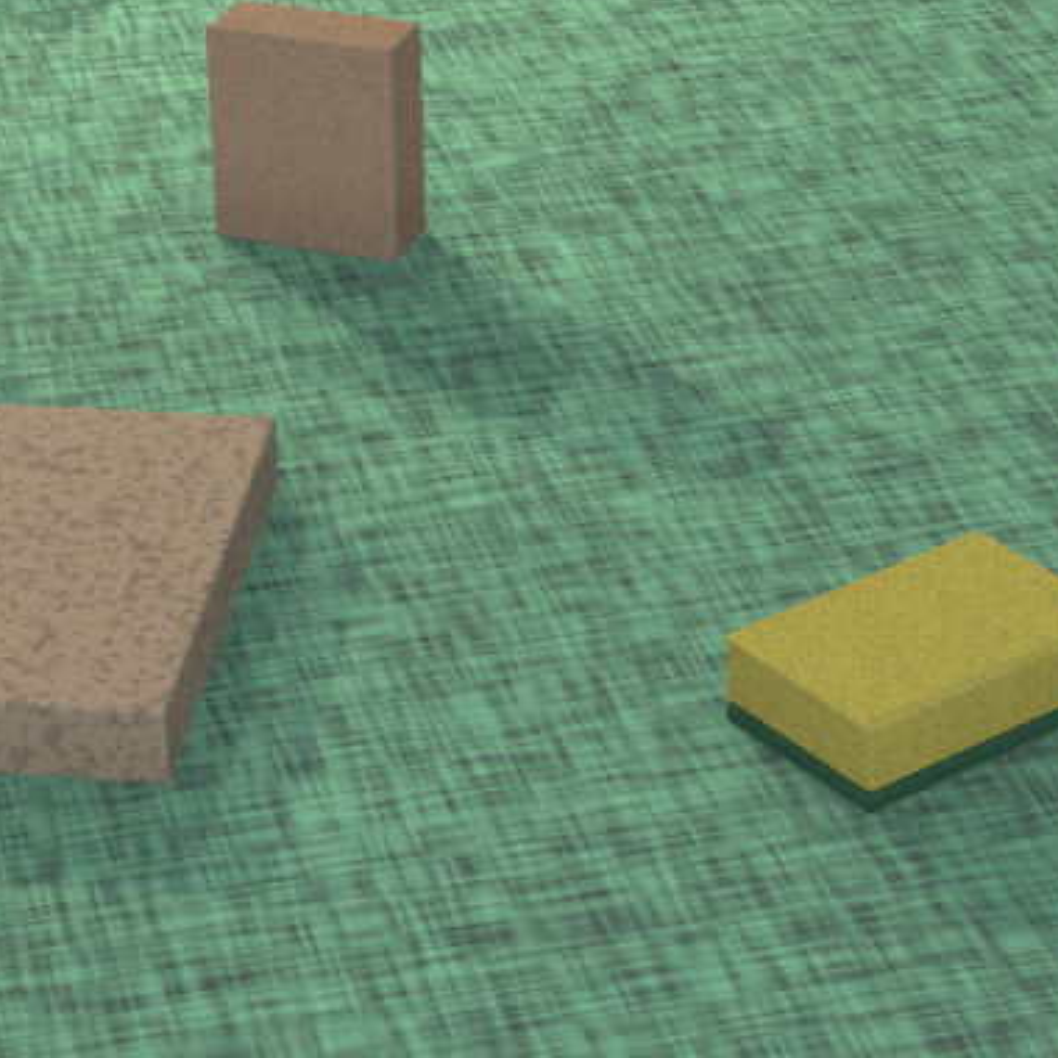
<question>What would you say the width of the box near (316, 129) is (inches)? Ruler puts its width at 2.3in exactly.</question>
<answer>2.3in.</answer>
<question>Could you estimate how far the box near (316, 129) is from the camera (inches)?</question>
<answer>44in.</answer>
